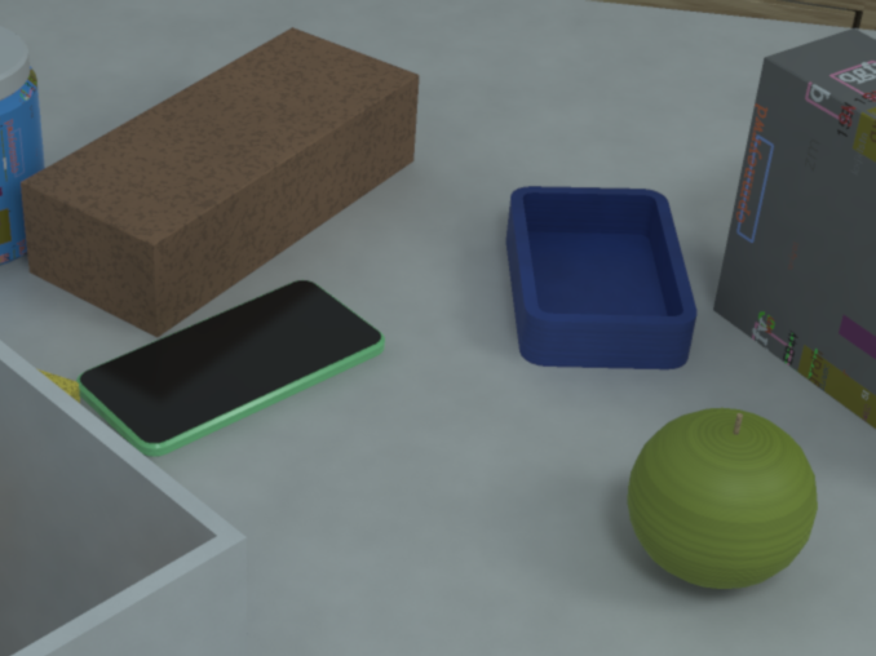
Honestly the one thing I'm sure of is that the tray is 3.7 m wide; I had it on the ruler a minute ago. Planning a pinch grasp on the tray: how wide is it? It looks closer to 3.7 inches, so I'd double-check that 3.7 m.
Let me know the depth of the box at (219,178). 38 inches.
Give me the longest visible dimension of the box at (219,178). 10.1 inches.
